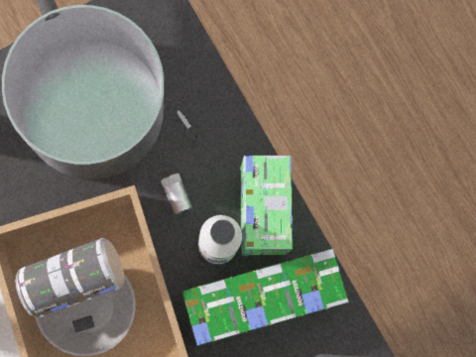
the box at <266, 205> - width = 63 mm.
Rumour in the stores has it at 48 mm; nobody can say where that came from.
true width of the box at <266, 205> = 63 mm.
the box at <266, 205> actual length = 126 mm.
